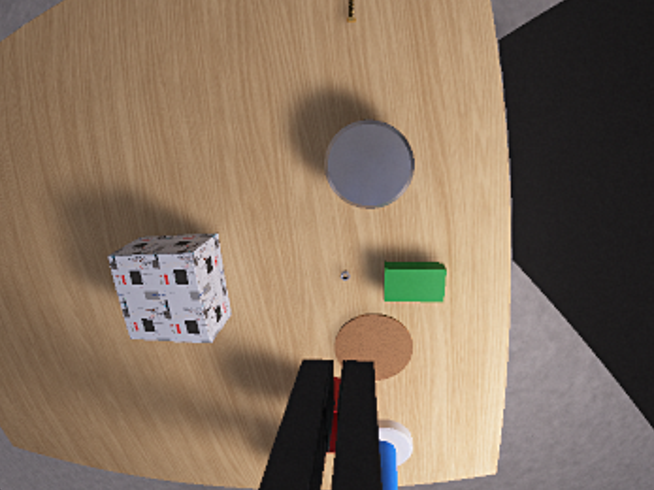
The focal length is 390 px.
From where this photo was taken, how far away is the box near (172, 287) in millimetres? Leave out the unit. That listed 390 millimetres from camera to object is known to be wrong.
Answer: 381
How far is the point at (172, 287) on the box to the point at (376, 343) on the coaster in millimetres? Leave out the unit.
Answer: 238
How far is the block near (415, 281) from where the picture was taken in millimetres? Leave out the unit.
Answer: 398
